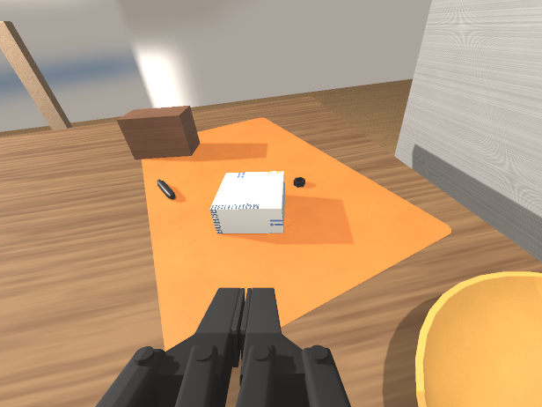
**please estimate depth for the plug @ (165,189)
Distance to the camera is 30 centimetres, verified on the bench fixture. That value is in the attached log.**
The plug @ (165,189) sits 30 centimetres from the camera.

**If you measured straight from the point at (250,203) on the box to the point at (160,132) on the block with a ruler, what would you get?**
The segment joining the point at (250,203) on the box and the point at (160,132) on the block has a length of 24.2 centimetres.

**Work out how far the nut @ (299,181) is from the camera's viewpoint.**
The nut @ (299,181) sits 29.5 centimetres from the camera.

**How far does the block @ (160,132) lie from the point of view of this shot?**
Relative to the camera, the block @ (160,132) sits at a depth of 37.7 centimetres.

